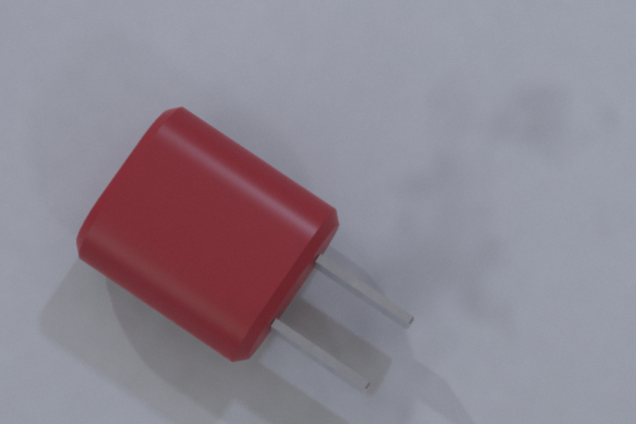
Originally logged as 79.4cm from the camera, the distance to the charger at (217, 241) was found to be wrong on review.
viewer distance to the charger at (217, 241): 38.4cm
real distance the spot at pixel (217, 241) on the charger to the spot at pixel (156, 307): 1.5cm
